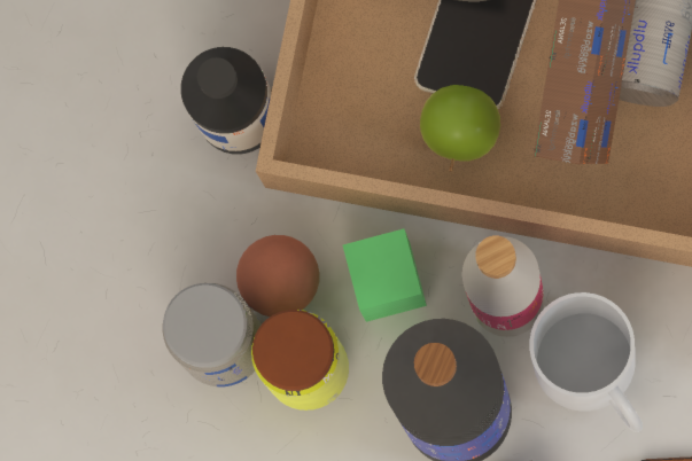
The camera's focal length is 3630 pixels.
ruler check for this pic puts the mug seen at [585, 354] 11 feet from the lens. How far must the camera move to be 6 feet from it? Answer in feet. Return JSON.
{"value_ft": 5}

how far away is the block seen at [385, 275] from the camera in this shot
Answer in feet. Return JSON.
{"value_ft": 11}

